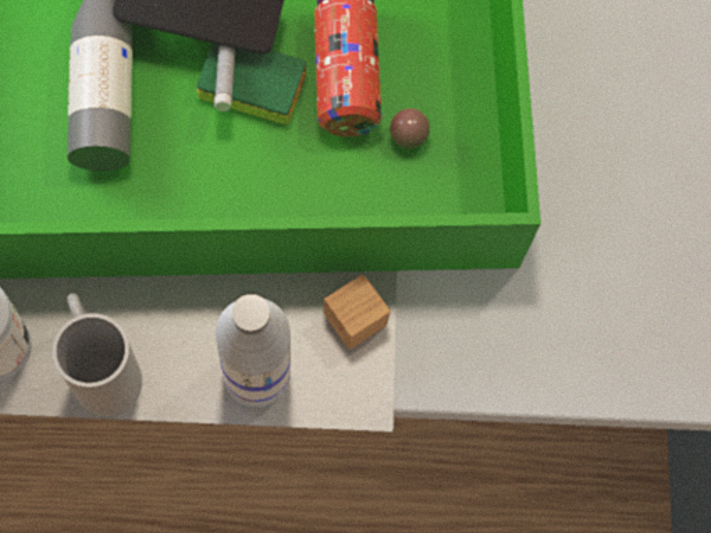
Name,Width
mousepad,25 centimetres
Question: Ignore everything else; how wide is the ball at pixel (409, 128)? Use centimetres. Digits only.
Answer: 4

